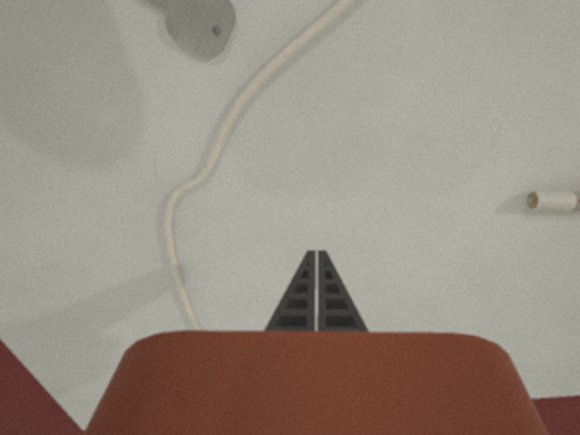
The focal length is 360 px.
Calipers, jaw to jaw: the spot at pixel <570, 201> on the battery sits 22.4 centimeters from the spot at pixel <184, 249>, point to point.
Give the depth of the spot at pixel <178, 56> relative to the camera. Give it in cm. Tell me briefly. The camera is 16.8 cm from the spot at pixel <178, 56>.
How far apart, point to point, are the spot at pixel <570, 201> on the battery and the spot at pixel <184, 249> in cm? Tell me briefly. It's 22.4 cm, as stated.
